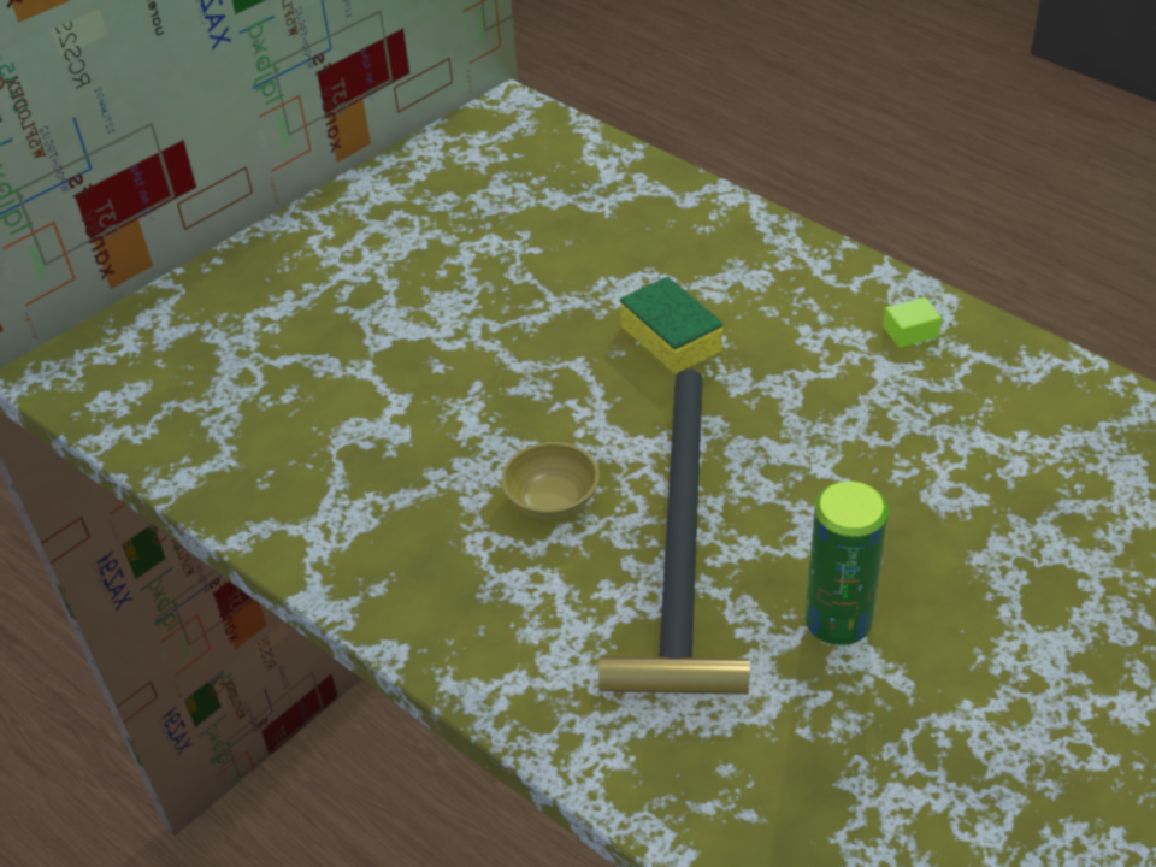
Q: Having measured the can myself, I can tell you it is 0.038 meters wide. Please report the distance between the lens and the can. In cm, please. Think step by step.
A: Actual size ≈ 3.8 cm (given)
Opposite edges: (809, 560), (879, 566)
Size in pixels = √((879 - 809)² + (566 - 560)²) = 70 px
Focal length ≈ 1470 px
Distance = focal length × actual size / size in pixels = 1470 × 3.8 / 70 = 79.8 cm
